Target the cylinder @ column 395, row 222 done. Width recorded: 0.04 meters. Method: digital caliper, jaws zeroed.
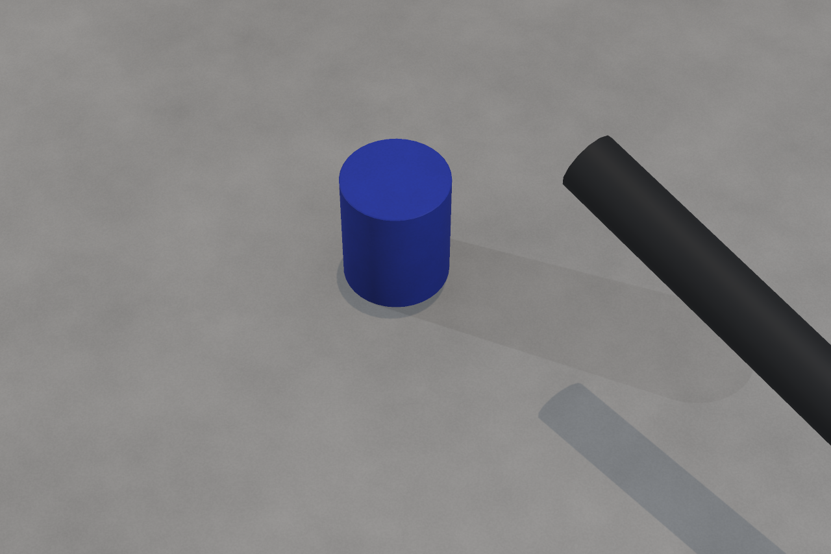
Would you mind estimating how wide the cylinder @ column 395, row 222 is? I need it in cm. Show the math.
True size ≈ 4.0 cm (your figure)
There's nothing to calculate: the width is 4.0 cm.
